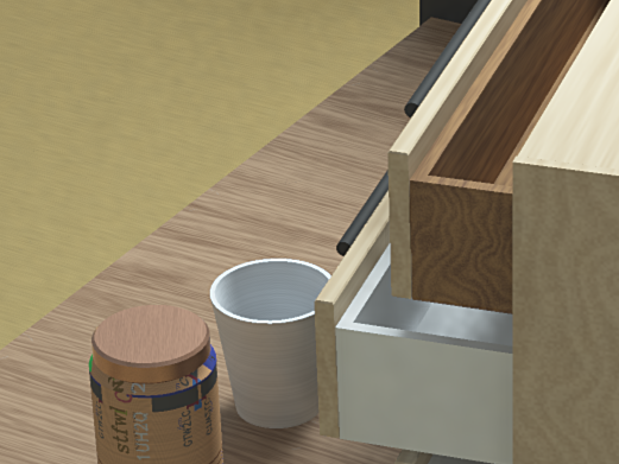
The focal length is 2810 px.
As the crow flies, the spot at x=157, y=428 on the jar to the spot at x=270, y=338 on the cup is 0.15 m.
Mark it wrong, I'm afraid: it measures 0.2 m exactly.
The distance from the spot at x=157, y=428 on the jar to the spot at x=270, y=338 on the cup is 0.2 m.
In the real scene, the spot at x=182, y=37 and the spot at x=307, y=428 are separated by 2.77 m, point to point.
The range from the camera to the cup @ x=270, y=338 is 2.43 m.
